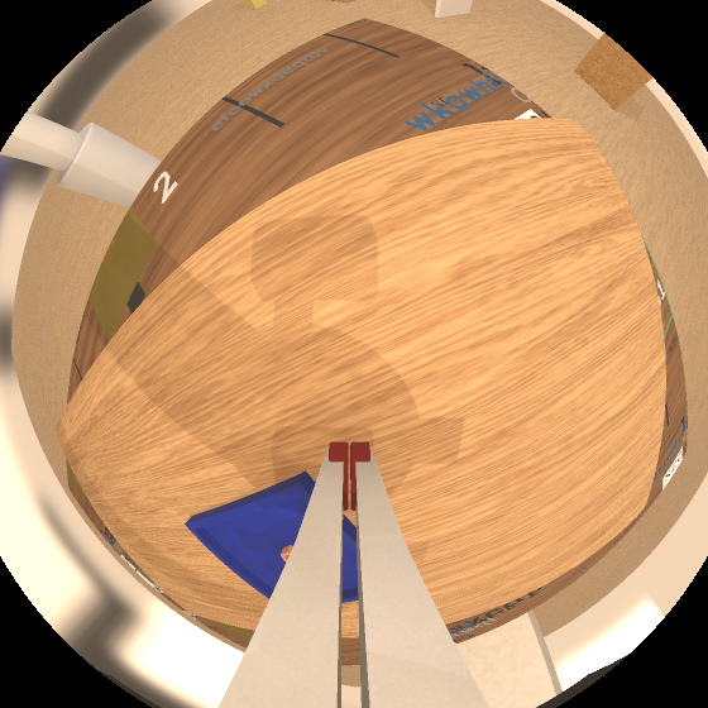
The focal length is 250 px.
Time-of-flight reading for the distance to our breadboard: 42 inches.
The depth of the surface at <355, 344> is 4.2 inches.
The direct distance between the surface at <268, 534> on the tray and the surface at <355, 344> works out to 5.2 inches.
